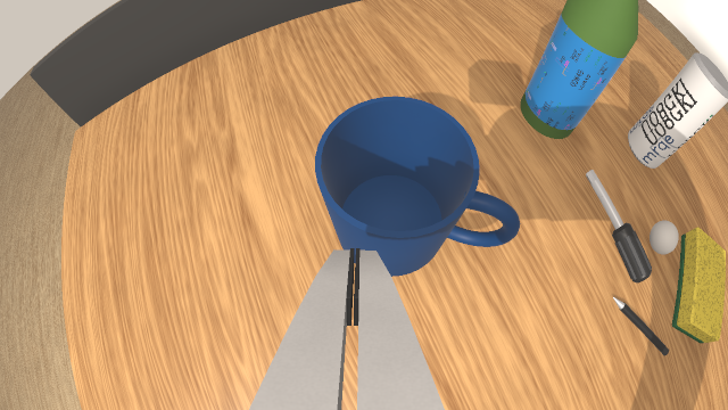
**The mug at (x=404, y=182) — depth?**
23.6 centimetres

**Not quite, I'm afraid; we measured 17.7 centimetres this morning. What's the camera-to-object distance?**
17.7 centimetres

